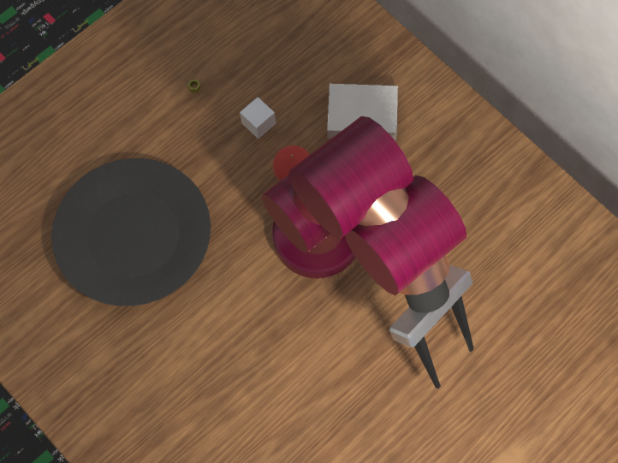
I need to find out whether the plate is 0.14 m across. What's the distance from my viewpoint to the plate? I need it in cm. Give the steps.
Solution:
Real span ≈ 25.6 cm
Endpoints: (52, 232), (210, 232)
Span in pixels = 210 − 52 = 158 px
Focal length ≈ 1080 px
Depth = focal length × real span ÷ span in pixels = 1080 × 25.6 ÷ 158 = 175.0 cm
